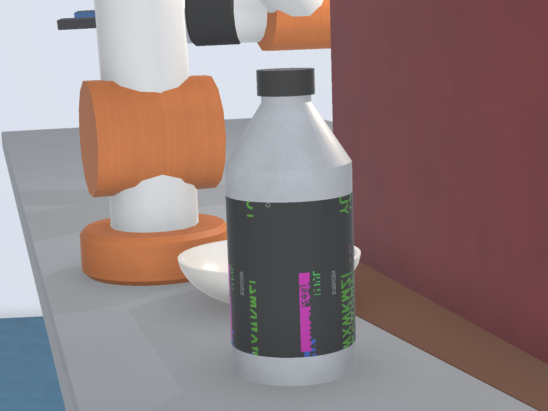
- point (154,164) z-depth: 0.791 m
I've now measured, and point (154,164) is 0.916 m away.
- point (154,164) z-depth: 0.916 m
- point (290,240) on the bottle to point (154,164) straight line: 0.303 m
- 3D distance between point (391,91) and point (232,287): 0.28 m
